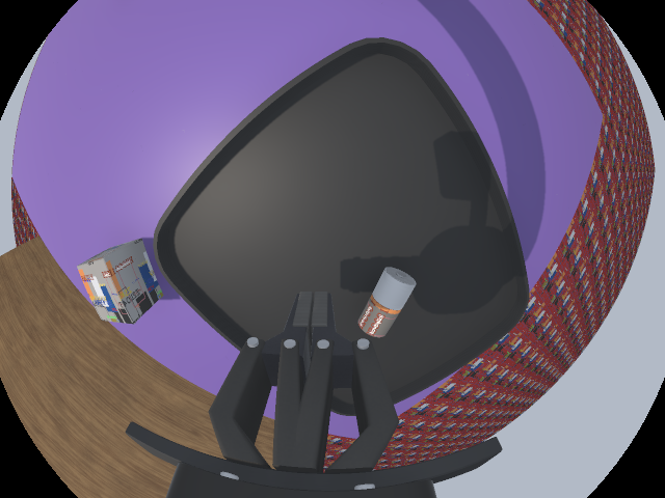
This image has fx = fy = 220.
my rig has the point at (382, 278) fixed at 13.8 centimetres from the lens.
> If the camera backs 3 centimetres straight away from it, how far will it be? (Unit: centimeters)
16.8 centimetres
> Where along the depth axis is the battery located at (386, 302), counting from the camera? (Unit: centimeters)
About 13.5 centimetres
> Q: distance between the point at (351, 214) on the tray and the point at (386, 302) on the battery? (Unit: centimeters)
About 6 centimetres
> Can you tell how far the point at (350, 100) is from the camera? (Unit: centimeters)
About 11.2 centimetres
